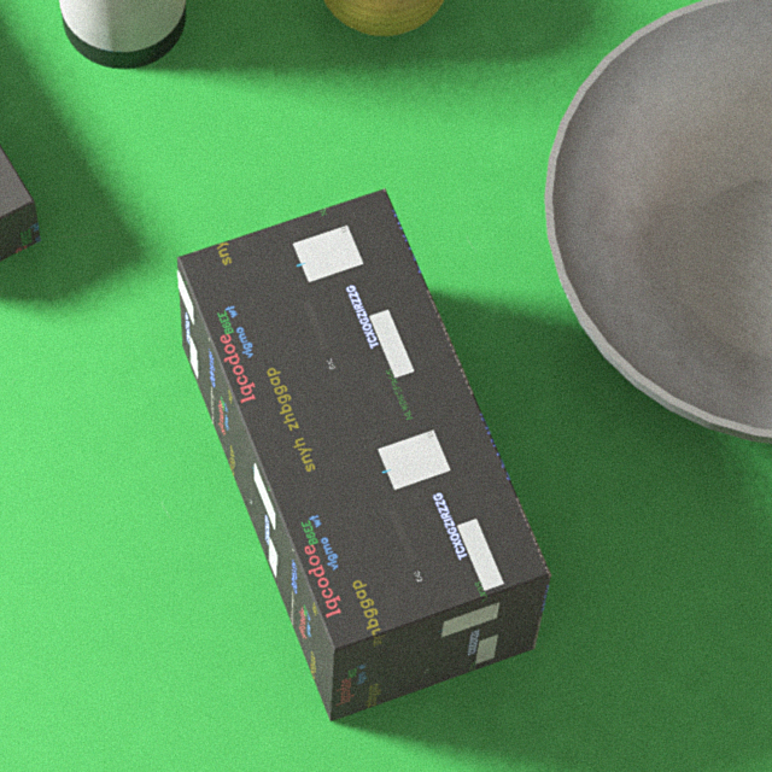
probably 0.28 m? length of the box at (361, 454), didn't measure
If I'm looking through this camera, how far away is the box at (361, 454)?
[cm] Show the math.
Actual span ≈ 18.4 cm
Opposite edges: (274, 225), (452, 678)
Span in pixels = √((452 - 274)² + (678 - 225)²) = 487 px
Focal length ≈ 3340 px
Depth = focal length × actual span / span in pixels = 3340 × 18.4 / 487 = 126.2 cm
